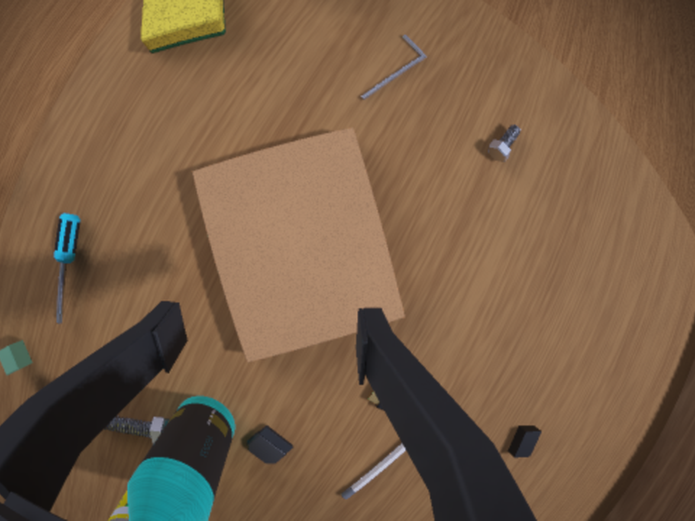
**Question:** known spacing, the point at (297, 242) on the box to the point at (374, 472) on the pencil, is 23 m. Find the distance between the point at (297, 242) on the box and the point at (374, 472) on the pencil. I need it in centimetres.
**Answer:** That 23 m doesn't fit this picture. I'd estimate 22.7 centimetres.

